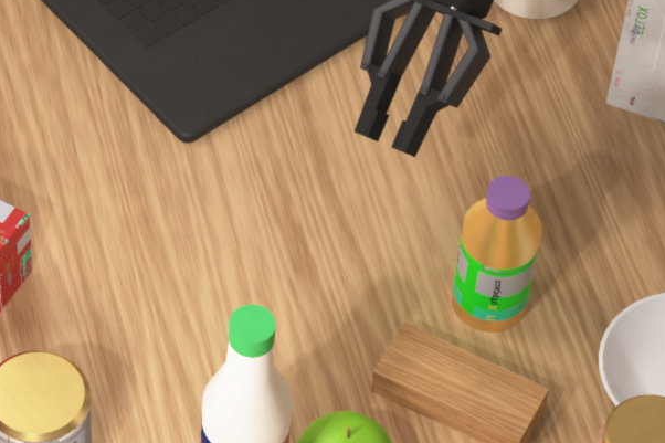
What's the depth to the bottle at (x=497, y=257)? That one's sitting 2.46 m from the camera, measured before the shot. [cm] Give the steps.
Depth ≈ 246.0 cm, as given
There's nothing to calculate: the depth is 246.0 cm.
